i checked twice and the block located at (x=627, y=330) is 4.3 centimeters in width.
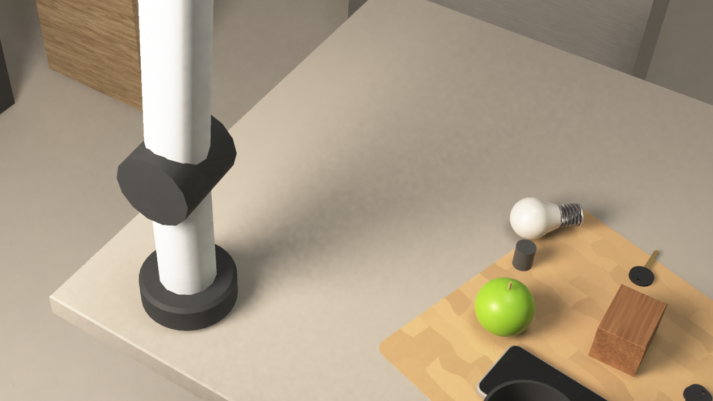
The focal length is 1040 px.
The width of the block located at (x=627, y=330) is 4.3 centimeters.
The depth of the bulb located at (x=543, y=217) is 98.5 centimeters.
